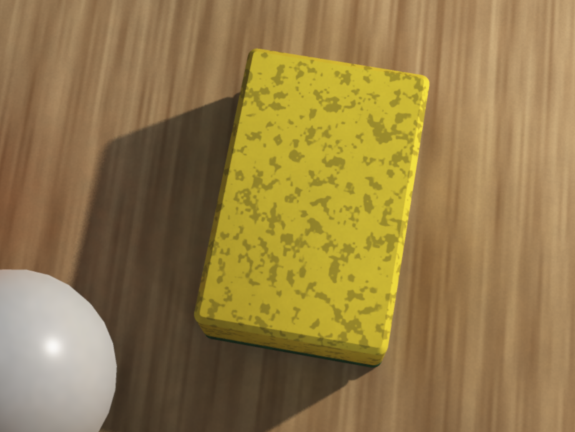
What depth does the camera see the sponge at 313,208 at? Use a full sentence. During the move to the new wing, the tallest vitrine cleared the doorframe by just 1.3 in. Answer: The scene depth at the sponge at 313,208 is 14 in.
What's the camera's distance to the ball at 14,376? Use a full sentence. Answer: The distance from the camera to the ball at 14,376 is 12 in.
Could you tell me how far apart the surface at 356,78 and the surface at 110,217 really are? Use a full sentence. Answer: From the surface at 356,78 to the surface at 110,217 it is 4 in.
